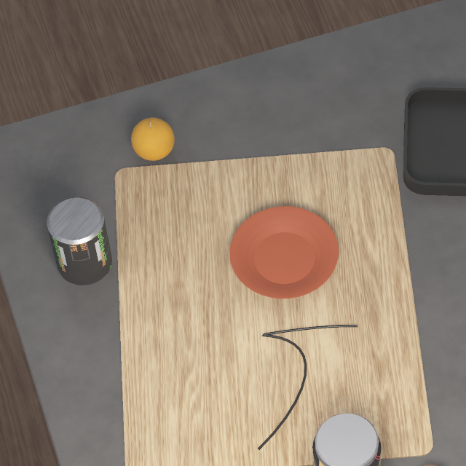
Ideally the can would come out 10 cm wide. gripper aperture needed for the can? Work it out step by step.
Depth ≈ 247.2 cm
Opposite edges: (52, 246), (107, 235)
Size in the image = √((107 − 52)² + (246 − 235)²) = 56 px
Focal length ≈ 1900 px
True size = depth × size in the image / focal length = 247.2 × 56 / 1900 = 7.3 cm
